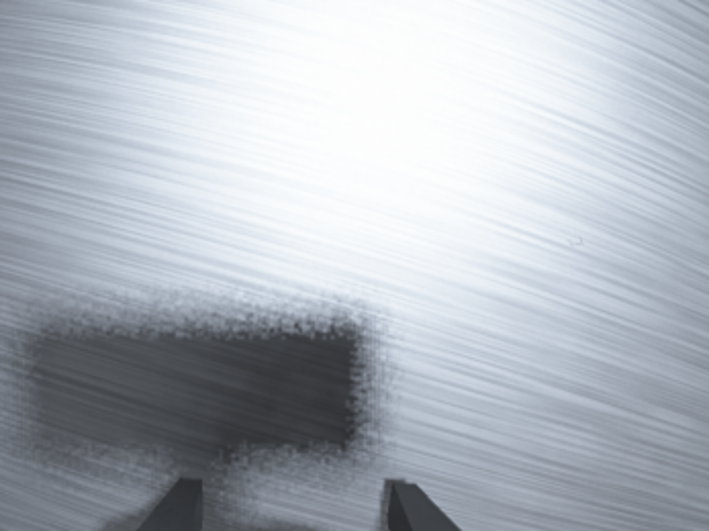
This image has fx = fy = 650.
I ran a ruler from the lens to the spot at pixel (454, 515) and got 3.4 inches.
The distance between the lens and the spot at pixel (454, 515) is 3.4 inches.
